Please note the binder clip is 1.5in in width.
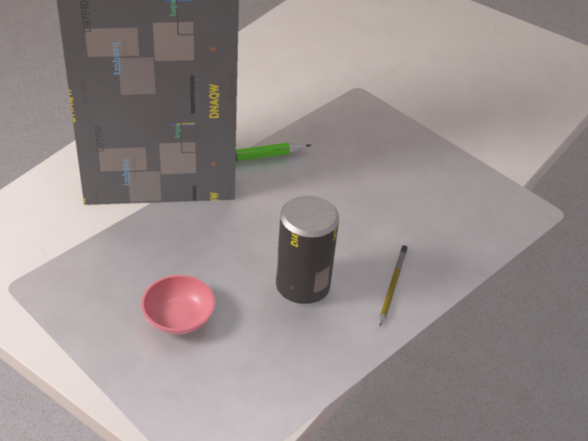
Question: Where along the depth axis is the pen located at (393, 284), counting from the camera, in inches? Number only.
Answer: 44.5

